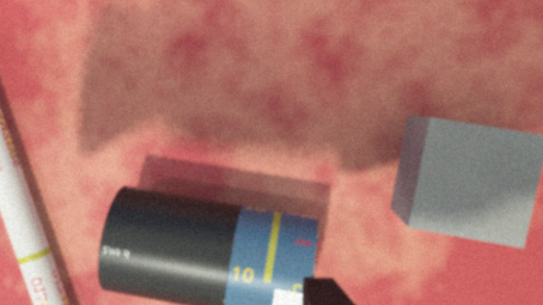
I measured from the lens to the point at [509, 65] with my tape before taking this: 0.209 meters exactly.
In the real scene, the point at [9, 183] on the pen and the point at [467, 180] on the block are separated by 0.158 meters, point to point.
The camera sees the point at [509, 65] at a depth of 0.209 meters.
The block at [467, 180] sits 0.179 meters from the camera.
